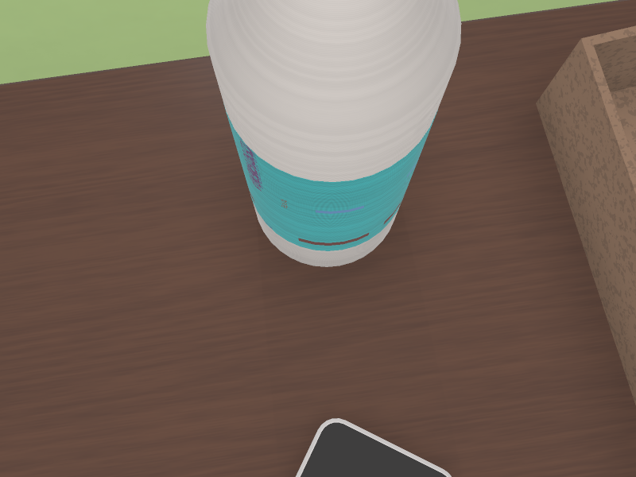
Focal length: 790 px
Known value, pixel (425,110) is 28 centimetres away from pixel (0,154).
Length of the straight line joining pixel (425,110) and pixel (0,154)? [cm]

From what you told me, 28 centimetres.

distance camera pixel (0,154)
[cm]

The camera is 42.4 centimetres from pixel (0,154).

